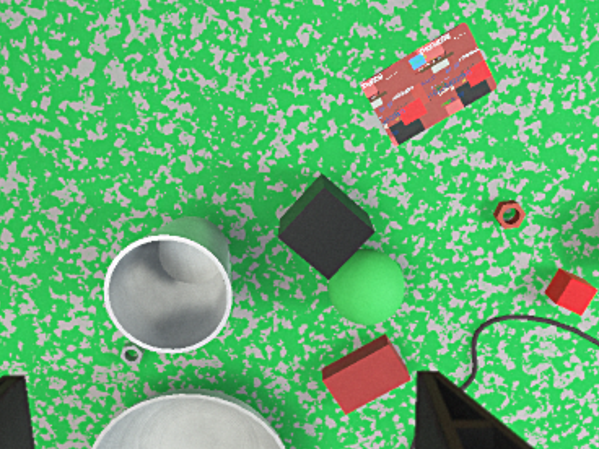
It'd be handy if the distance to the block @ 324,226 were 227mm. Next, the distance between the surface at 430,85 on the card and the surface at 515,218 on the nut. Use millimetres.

~122 millimeters.

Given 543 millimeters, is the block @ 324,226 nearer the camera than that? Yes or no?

Yes.

